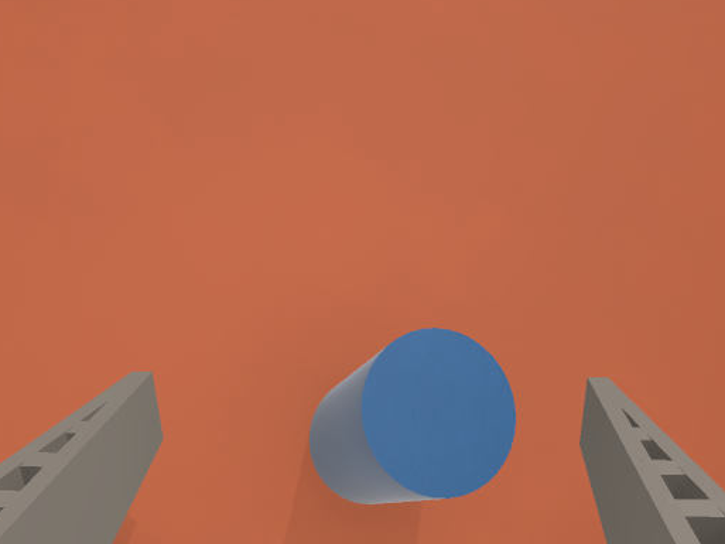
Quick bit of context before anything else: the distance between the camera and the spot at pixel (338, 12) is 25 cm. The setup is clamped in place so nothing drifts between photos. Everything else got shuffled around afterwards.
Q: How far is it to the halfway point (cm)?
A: 12.5 cm
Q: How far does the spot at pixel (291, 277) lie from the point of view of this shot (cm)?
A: approximately 20.8 cm
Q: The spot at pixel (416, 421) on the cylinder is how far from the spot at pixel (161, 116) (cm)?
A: approximately 13.6 cm
